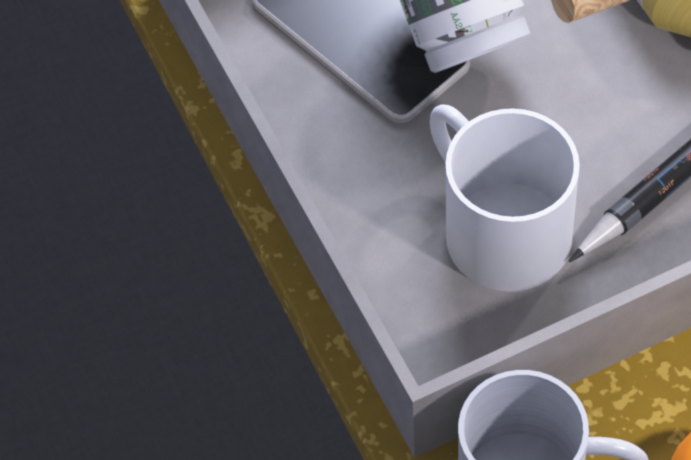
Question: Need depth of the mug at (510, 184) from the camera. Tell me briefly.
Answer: I'd estimate 4.6 feet.

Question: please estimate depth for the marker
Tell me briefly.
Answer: Around 4.5 feet.

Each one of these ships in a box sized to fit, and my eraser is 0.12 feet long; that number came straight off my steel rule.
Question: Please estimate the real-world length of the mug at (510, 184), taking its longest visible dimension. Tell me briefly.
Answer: close to 0.4 feet

